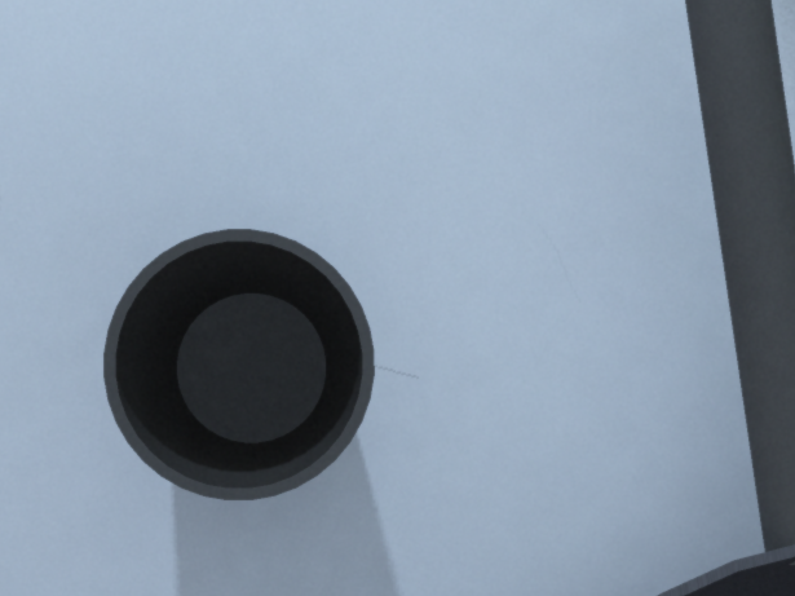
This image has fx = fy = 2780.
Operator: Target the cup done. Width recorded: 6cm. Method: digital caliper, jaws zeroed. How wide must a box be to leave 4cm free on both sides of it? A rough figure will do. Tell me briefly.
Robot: That would be 14cm.
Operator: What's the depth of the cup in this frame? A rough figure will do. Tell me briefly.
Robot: That's 69cm.
